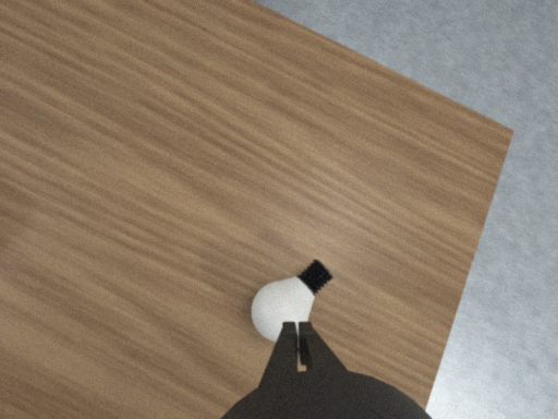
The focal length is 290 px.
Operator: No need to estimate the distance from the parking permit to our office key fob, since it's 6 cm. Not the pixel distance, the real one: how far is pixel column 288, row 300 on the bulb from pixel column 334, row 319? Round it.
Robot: My estimate is 8 cm.
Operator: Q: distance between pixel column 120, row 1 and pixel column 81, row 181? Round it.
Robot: Just about 23 cm.
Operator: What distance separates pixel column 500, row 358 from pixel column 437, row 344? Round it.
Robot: Roughly 113 cm in a straight line.
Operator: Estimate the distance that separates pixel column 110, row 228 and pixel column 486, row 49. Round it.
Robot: Close to 183 cm.
